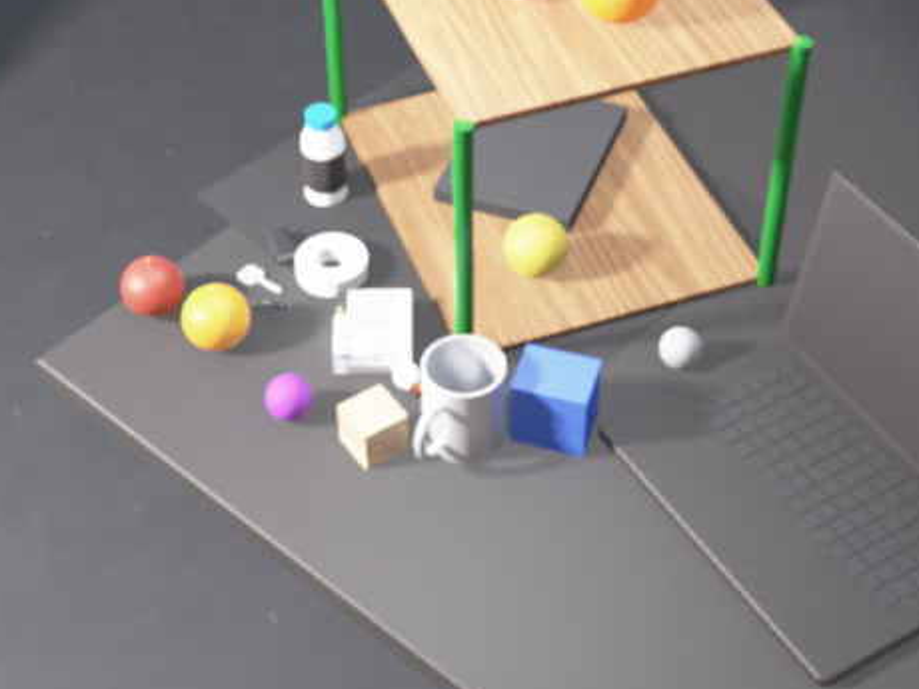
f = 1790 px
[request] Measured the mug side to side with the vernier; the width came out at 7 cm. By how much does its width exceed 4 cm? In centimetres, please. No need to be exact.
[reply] 3 cm
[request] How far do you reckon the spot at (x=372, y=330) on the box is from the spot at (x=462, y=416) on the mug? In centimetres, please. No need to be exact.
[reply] approx. 16 cm
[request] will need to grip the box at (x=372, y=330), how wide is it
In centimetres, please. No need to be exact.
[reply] approx. 7 cm
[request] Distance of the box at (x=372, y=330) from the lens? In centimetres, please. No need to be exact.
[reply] approx. 165 cm
